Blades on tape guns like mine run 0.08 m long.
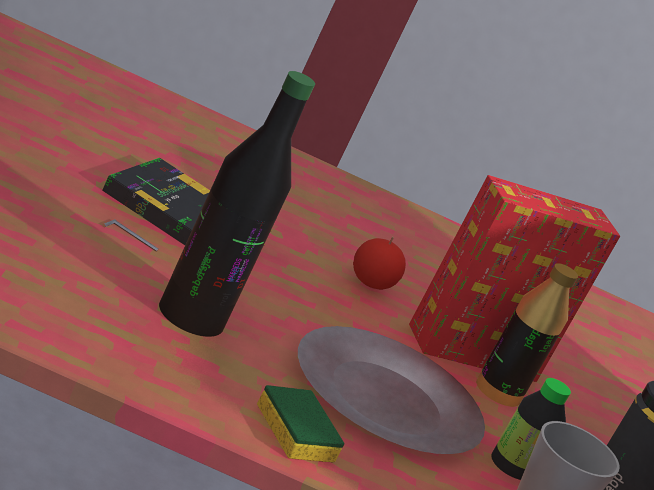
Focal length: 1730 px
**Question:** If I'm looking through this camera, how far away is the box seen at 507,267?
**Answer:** 2.01 m.

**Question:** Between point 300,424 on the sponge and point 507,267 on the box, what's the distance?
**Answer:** 0.39 m.

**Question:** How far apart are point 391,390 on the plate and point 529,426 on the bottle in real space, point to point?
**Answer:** 0.16 m.

